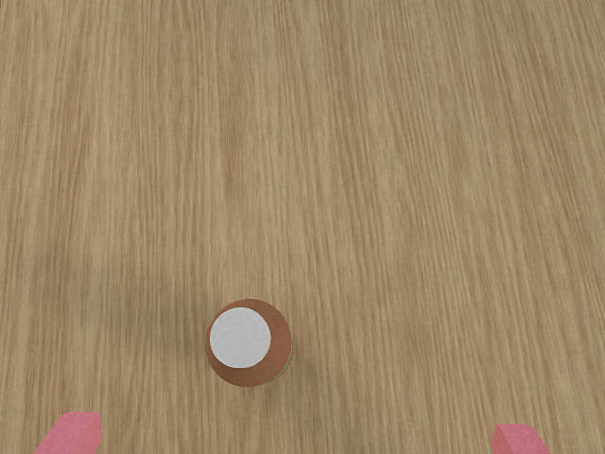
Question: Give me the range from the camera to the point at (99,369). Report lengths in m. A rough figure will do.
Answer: 0.37 m.

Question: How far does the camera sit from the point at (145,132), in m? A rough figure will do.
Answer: 0.42 m.

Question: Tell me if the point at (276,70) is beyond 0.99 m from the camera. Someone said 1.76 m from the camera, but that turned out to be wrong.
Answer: No.

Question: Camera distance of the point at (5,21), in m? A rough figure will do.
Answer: 0.46 m.

